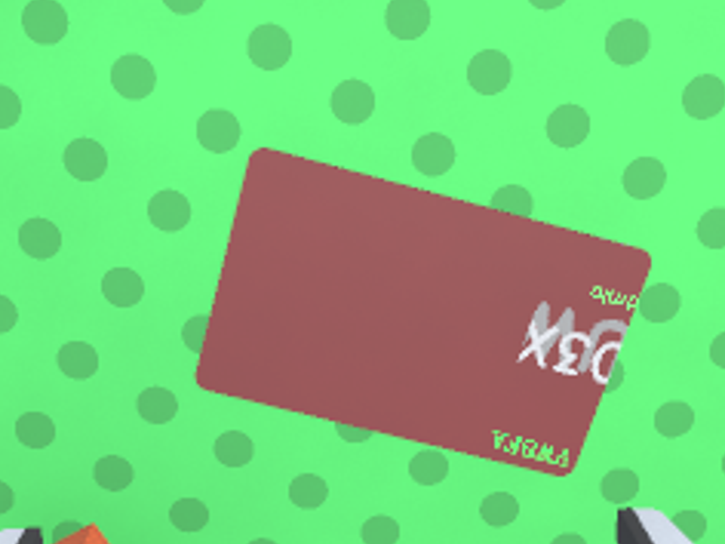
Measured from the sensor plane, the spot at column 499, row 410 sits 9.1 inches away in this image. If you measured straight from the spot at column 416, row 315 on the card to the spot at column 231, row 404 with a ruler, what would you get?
2.1 inches
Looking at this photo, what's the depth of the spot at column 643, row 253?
8.7 inches
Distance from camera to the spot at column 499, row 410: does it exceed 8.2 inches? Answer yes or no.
yes
